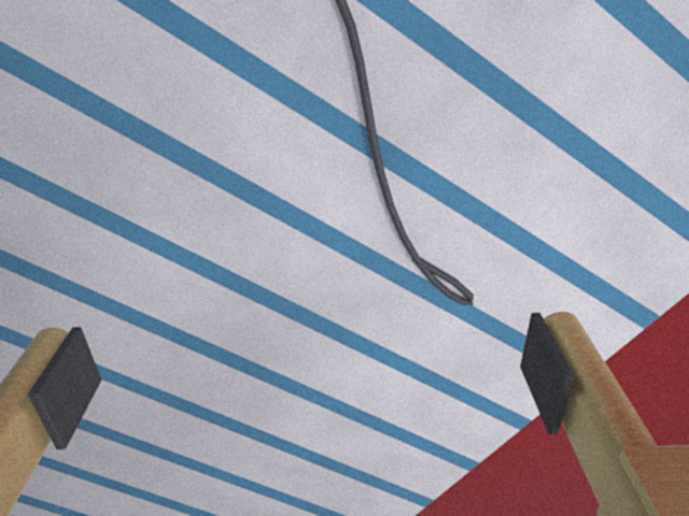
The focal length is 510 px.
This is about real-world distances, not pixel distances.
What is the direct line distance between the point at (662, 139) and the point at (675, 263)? 8.3 cm.
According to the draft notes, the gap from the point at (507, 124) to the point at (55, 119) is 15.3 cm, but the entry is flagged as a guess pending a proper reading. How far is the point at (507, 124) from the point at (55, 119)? 22.5 cm.
